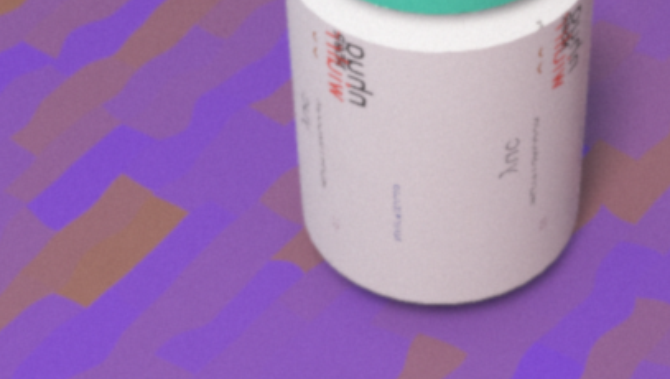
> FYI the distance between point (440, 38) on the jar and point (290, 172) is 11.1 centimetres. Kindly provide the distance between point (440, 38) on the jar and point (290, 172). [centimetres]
11.1 centimetres
